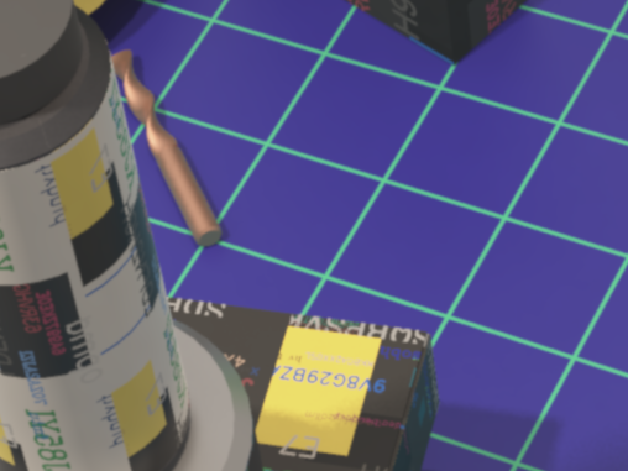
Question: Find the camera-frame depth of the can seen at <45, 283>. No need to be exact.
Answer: 72 cm

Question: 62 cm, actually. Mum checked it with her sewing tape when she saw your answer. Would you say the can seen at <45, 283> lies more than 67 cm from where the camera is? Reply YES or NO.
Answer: NO

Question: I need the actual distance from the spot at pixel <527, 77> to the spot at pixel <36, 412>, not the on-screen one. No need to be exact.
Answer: 29 cm

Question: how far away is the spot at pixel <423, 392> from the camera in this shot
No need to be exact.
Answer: 78 cm

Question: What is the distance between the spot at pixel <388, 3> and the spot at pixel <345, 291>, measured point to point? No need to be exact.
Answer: 9 cm

